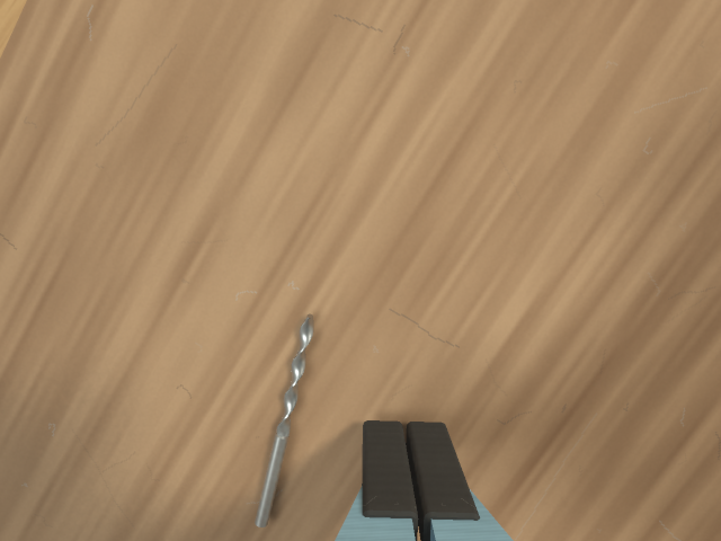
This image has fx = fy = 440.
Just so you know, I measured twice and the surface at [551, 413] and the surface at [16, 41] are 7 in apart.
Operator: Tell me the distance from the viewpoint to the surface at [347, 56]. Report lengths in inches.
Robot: Around 4 in.
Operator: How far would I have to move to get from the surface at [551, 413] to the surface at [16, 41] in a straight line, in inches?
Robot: 7 in.
